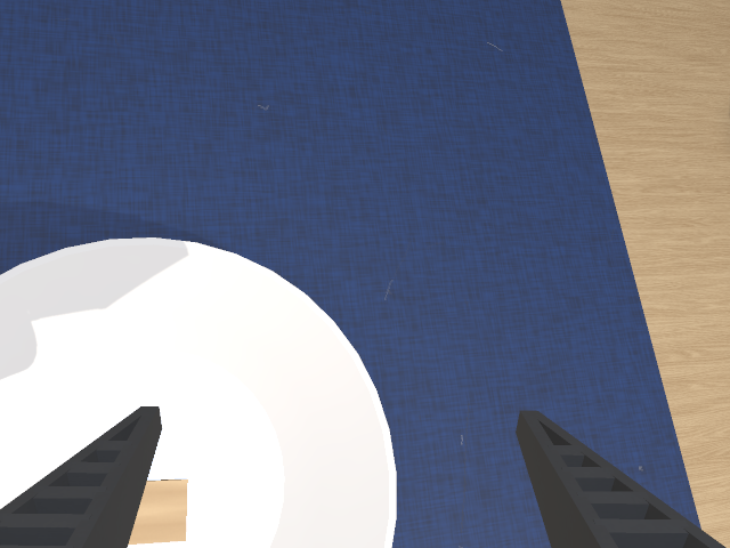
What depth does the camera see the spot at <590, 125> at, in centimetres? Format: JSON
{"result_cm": 35.4}
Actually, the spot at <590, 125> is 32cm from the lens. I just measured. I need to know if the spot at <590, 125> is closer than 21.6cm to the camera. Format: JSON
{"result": false}
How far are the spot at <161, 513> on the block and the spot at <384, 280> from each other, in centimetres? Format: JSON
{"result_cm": 12.5}
